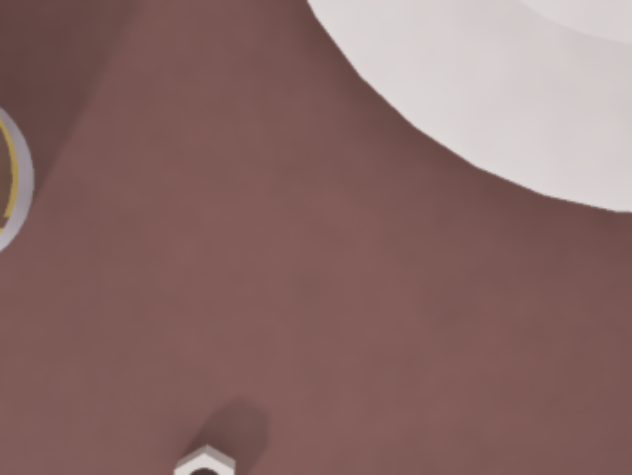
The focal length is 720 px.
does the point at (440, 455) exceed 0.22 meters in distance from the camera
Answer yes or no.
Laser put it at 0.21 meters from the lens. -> no
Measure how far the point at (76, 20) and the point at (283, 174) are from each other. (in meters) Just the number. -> 0.07
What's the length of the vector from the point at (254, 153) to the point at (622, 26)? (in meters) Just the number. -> 0.11
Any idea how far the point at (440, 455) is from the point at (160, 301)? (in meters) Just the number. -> 0.09
